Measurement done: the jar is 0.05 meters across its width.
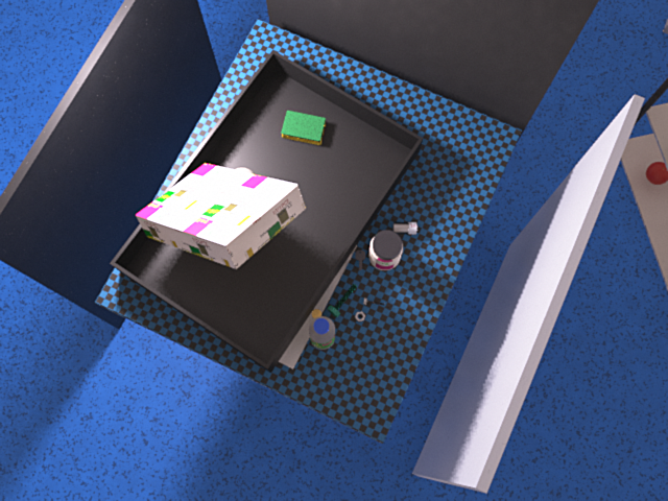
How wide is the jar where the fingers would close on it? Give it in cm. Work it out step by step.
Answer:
Real size ≈ 5.0 cm (as stated)
There's nothing to calculate: the width is 5.0 cm.
